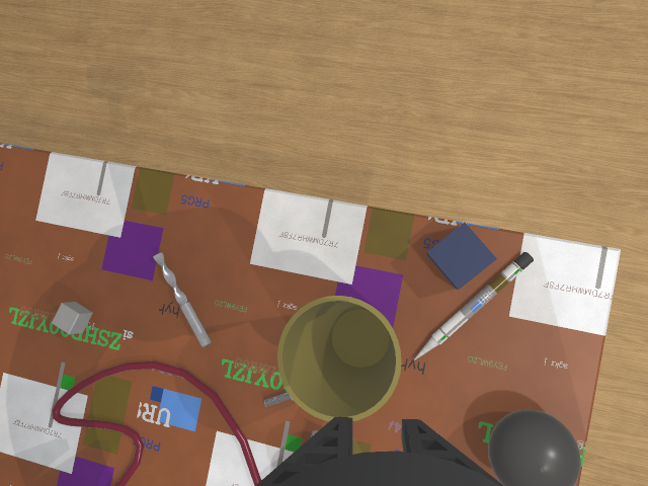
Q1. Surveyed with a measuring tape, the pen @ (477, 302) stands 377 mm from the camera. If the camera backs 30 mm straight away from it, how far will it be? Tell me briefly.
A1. That would be 407 mm.

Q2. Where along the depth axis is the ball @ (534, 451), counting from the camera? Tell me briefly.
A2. The ball @ (534, 451) sits 321 mm from the camera.

